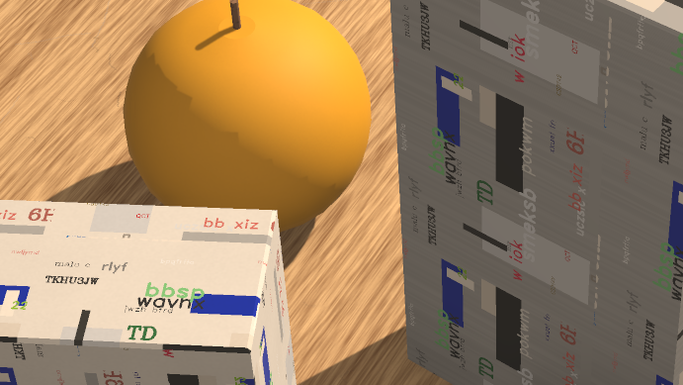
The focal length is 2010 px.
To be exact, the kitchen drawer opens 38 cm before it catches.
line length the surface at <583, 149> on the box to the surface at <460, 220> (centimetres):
6
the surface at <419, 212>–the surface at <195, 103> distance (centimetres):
8
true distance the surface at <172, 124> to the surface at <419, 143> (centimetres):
10
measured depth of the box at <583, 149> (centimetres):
49
